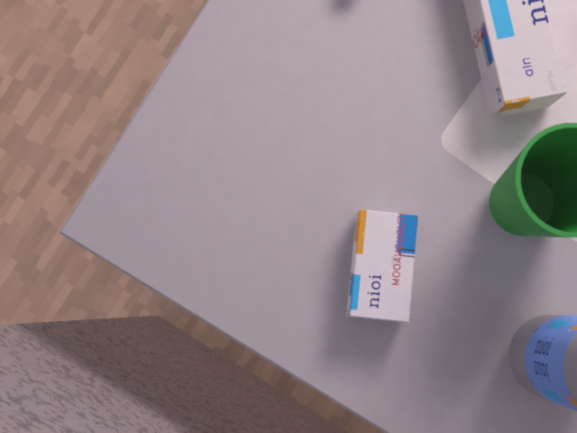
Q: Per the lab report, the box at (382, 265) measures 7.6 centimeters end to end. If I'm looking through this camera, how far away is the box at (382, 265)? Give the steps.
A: Actual size = 7.6 cm (from the question)
Endpoints: (377, 318), (387, 212)
Apparent size = √((387 − 377)² + (318 − 212)²) = 106 px
Focal length ≈ 790 px
Depth = focal length × actual size / apparent size = 790 × 7.6 / 106 = 56.6 cm
